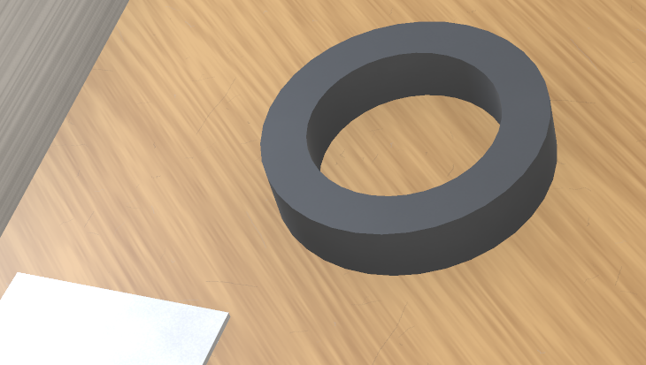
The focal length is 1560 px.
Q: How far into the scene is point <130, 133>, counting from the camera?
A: around 26.1 inches
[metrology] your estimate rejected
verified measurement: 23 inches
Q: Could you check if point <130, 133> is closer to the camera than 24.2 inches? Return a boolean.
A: true
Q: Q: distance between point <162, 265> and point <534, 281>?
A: around 5.1 inches
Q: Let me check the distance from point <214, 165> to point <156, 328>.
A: around 2.9 inches
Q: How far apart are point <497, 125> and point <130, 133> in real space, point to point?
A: around 5.4 inches
